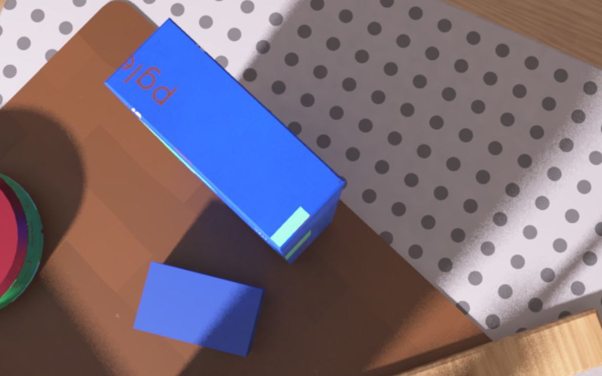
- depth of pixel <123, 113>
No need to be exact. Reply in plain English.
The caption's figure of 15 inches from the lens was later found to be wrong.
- It's 19 inches away.
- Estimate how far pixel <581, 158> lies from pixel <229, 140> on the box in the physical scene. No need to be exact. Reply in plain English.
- Straight line: 10 inches.
